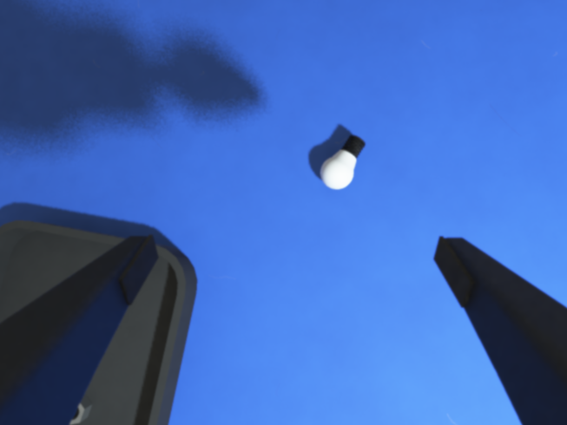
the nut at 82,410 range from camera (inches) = 9.2
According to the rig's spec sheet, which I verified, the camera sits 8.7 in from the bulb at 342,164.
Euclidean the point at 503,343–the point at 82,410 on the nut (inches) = 10.2
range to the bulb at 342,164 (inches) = 8.7
